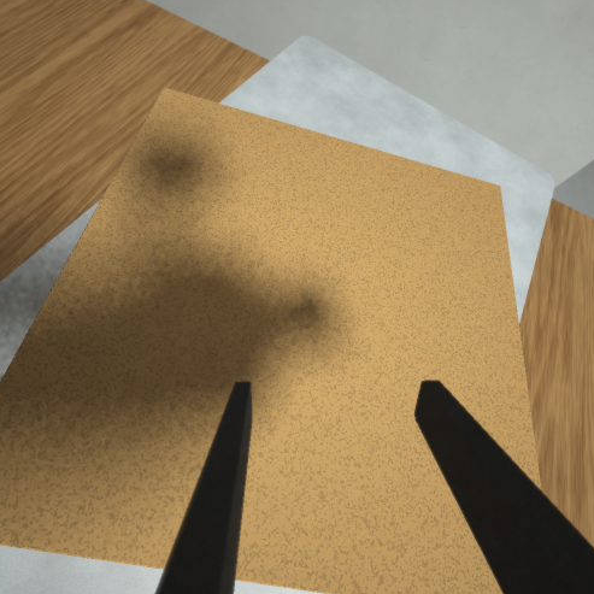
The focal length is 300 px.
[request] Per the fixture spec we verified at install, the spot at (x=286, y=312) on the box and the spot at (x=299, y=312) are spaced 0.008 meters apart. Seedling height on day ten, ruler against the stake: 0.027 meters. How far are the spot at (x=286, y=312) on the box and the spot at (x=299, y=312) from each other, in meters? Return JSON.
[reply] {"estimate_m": 0.008}
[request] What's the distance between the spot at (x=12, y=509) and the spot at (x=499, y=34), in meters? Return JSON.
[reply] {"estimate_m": 0.748}
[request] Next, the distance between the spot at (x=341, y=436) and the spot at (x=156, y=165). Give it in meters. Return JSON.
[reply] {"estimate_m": 0.202}
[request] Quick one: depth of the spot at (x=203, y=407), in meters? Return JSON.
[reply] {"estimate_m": 0.15}
